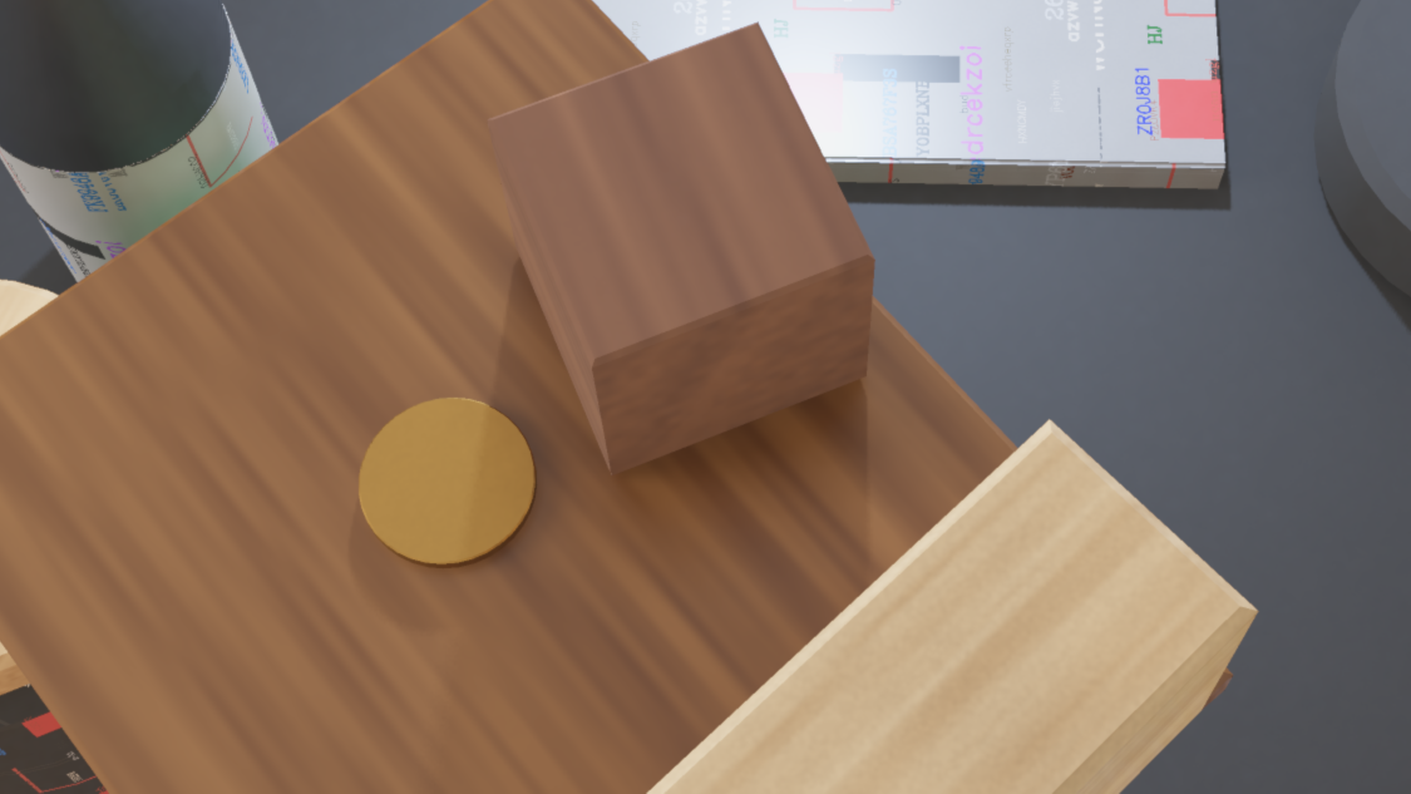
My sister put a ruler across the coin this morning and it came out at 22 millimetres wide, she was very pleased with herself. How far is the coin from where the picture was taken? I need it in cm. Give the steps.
Real span ≈ 2.2 cm (as stated)
Edge pixels: (359, 482), (536, 482)
Span in the image = 536 - 359 = 177 px
Focal length ≈ 2390 px
Depth = focal length * real span / span in the image = 2390 * 2.2 / 177 = 29.7 cm
